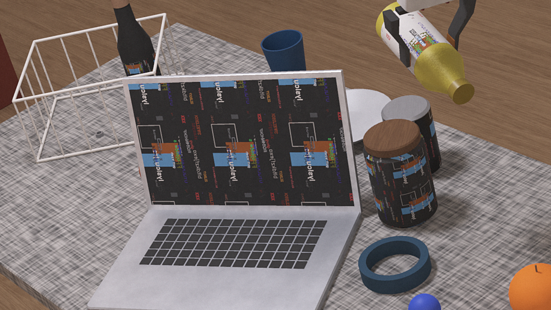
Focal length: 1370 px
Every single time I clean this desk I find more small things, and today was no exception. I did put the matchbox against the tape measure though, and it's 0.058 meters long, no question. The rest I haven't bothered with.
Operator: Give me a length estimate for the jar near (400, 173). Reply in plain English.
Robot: Approximately 0.16 meters.
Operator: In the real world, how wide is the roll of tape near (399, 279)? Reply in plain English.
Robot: 0.1 meters
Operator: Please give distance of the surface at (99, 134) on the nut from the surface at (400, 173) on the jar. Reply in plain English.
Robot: Estimated: 0.69 meters.
